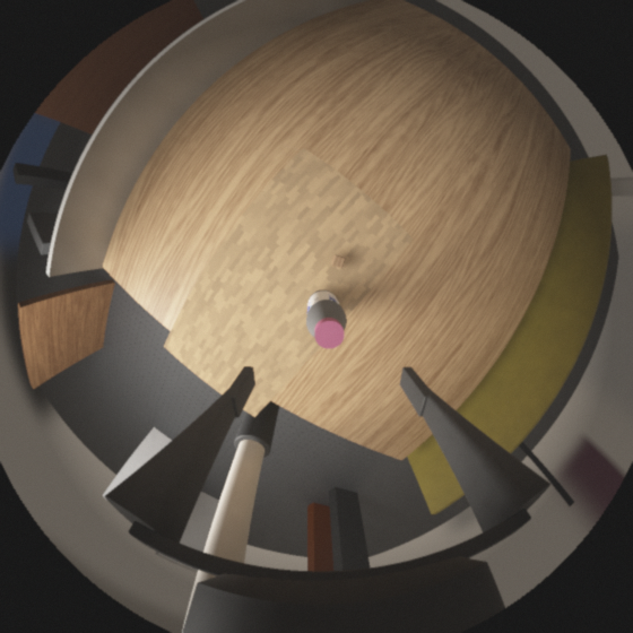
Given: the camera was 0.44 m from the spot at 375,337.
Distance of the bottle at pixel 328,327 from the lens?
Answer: 0.243 m
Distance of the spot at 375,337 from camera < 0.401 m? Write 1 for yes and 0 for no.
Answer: 0
